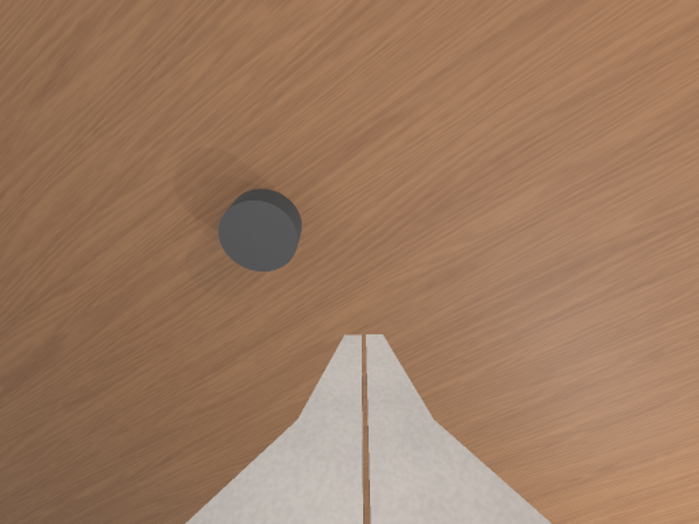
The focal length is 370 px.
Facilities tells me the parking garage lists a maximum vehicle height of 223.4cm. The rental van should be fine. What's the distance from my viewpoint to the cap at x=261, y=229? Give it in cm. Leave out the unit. 23.4
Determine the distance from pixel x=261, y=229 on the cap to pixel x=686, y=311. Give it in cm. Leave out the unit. 32.5
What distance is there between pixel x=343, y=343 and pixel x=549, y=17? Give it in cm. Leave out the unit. 21.4
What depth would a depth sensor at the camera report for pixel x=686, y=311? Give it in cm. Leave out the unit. 28.9
